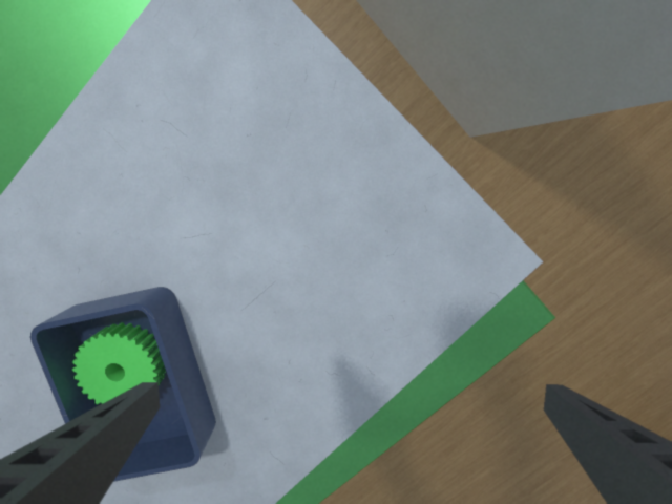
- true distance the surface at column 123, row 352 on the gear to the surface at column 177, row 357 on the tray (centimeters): 3.8
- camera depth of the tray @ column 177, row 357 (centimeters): 27
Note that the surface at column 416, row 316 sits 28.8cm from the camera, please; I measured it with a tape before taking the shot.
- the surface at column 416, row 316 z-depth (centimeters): 28.8
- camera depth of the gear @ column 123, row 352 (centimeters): 27.3
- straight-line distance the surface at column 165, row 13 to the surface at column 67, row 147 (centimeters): 10.6
